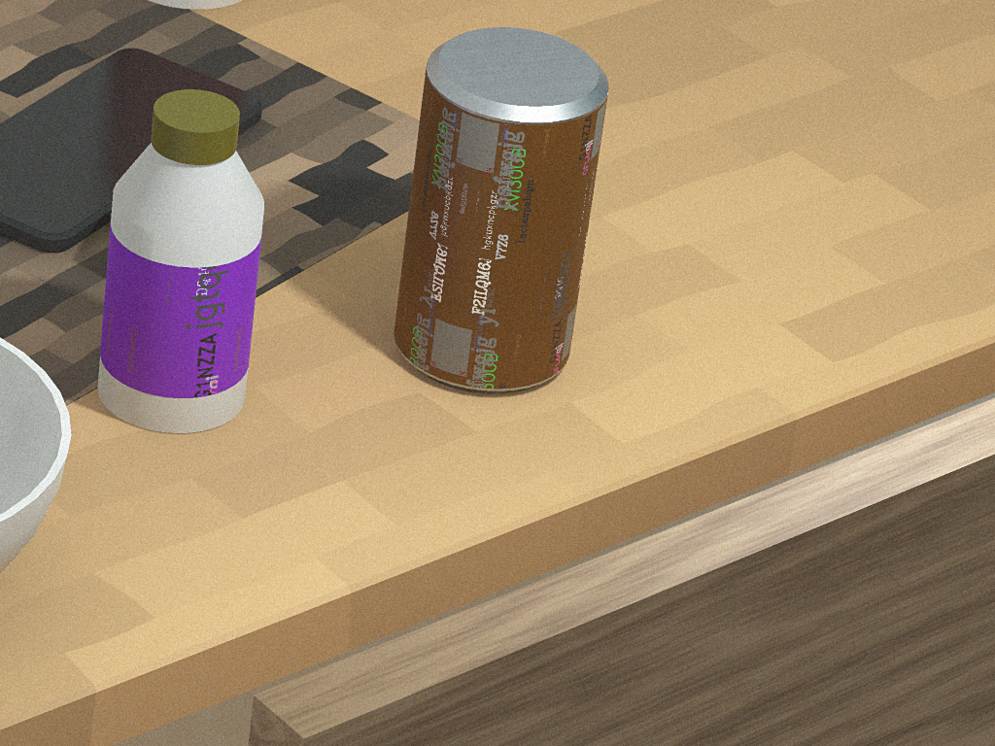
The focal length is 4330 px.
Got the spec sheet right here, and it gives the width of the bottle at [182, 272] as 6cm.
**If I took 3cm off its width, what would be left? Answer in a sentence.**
Going by the figure you gave, it's 3cm.

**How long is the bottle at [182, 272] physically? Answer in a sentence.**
The overall length of the bottle at [182, 272] works out to 14cm.

